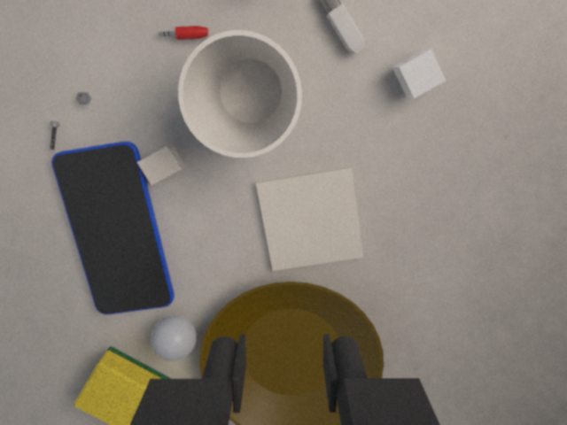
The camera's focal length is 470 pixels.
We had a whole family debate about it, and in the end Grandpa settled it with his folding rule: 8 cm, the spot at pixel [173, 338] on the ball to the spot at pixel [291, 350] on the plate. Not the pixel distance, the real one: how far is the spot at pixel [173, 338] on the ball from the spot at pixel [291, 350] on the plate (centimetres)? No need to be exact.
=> 8 cm
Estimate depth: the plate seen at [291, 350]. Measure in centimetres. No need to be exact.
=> ~32 cm
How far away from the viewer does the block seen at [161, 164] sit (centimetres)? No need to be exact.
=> ~28 cm
